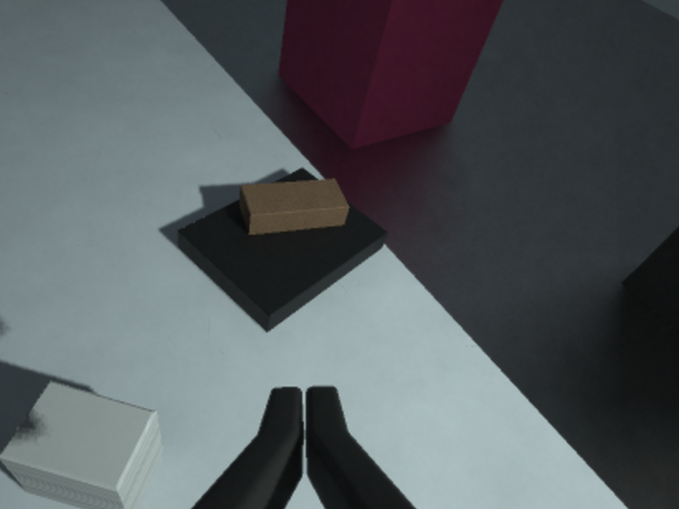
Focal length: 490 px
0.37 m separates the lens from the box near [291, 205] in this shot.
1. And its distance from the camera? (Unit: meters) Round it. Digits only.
0.37
